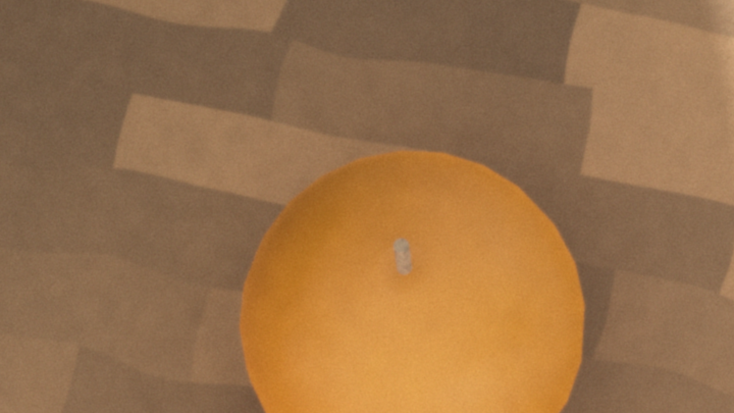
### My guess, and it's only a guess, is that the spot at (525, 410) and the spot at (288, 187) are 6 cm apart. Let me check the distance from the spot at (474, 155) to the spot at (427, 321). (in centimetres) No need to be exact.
8 cm

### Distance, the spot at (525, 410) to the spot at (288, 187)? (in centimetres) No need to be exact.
8 cm

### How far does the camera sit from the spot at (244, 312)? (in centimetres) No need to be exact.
45 cm

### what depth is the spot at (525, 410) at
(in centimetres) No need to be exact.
44 cm

